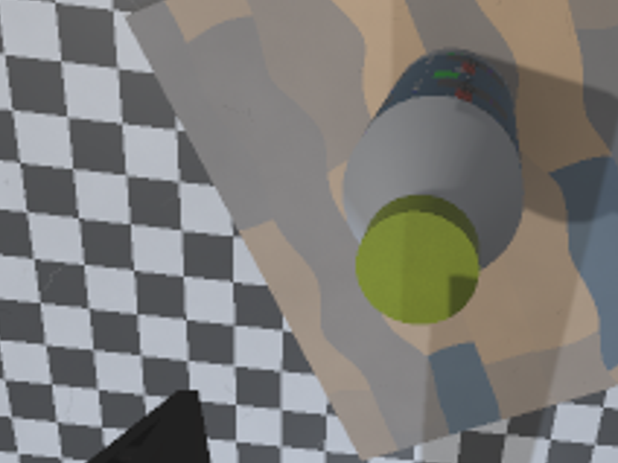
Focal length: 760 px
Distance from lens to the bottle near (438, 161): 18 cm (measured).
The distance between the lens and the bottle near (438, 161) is 18 cm.
